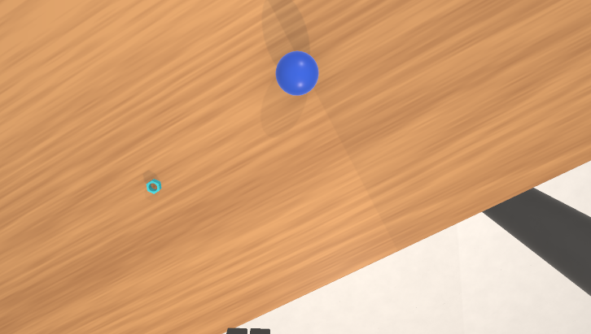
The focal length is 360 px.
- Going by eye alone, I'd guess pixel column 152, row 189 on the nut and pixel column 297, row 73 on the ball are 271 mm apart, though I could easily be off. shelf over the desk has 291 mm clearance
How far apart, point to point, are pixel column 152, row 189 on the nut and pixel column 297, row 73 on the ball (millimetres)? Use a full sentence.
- Between pixel column 152, row 189 on the nut and pixel column 297, row 73 on the ball, the distance is 195 mm.
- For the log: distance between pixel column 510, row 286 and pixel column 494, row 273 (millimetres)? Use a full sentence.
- In the real scene, pixel column 510, row 286 and pixel column 494, row 273 are separated by 98 mm, point to point.
